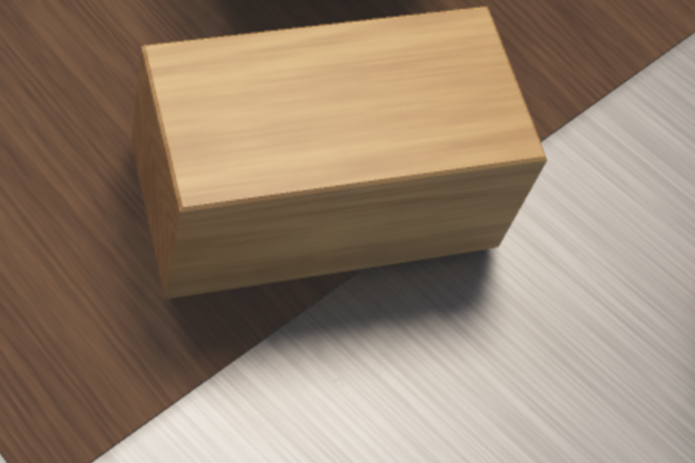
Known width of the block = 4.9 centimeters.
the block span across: 4.9 centimeters
